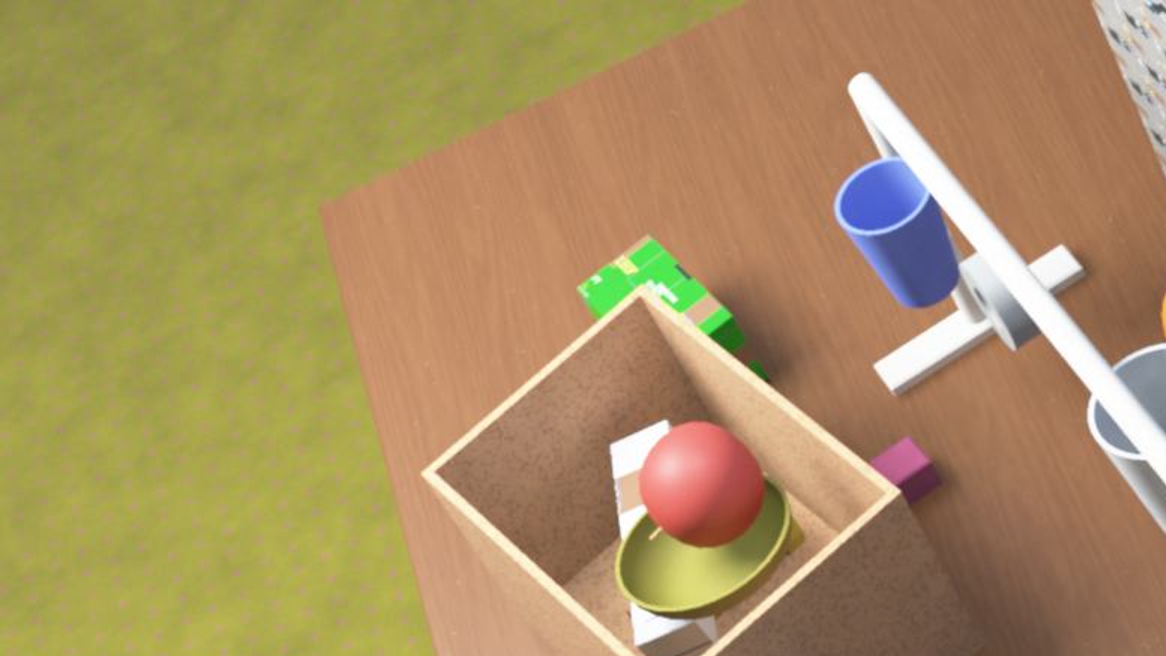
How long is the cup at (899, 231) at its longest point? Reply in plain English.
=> 0.1 meters, roughly.
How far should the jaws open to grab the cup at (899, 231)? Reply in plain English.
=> It's about 0.06 meters across.
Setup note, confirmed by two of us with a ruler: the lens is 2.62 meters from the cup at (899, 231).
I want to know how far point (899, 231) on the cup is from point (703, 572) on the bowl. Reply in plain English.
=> Straight line: 0.26 meters.
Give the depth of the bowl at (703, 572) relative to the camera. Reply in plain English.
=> 2.63 meters.
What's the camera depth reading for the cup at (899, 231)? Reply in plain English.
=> You said it's 2.62 meters.
